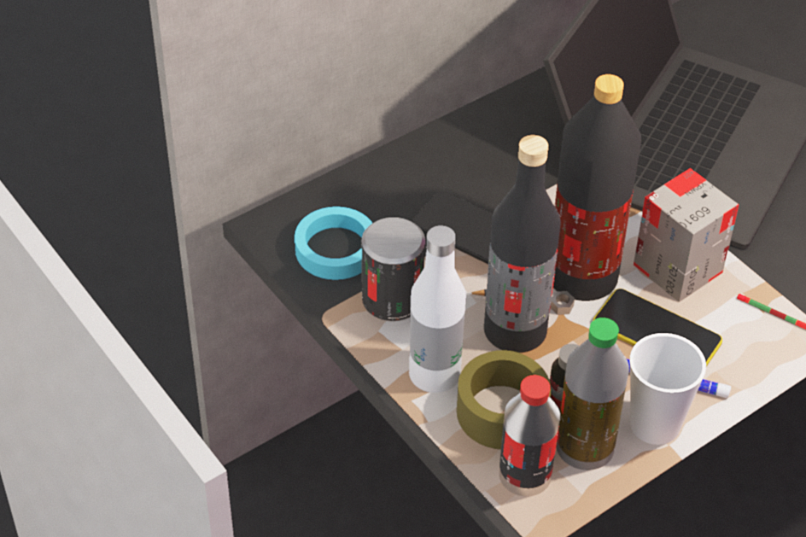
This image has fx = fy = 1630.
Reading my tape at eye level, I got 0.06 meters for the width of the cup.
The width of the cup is 0.06 meters.
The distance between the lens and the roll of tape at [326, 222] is 1.7 meters.
